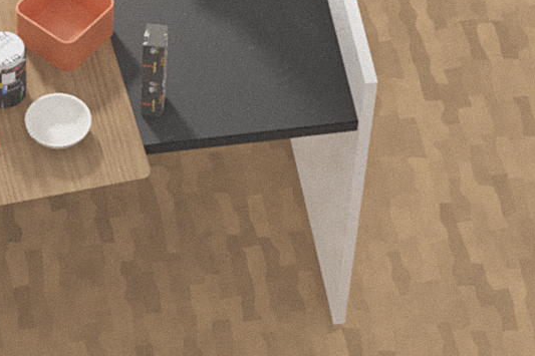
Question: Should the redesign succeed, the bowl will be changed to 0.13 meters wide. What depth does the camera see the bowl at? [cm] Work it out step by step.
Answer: Real size ≈ 10.8 cm
Edge pixels: (25, 120), (90, 120)
Apparent size = 90 - 25 = 65 px
Focal length ≈ 2880 px
Depth = focal length × real size / apparent size = 2880 × 10.8 / 65 = 478.5 cm
